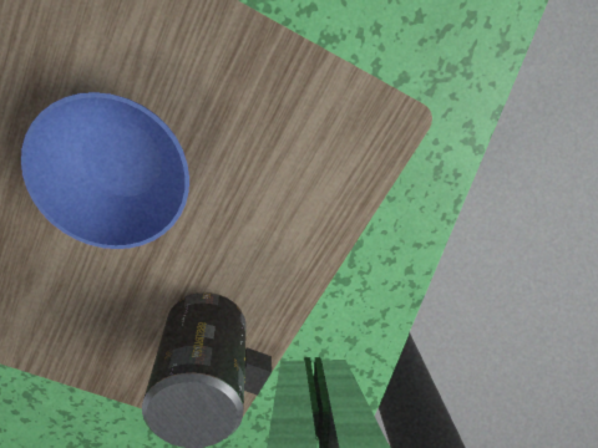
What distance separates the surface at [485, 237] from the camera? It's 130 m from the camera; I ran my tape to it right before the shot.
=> It looks closer to 126 cm, so I'd double-check that 130 m.
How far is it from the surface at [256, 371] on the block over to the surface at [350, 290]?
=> 11.7 cm
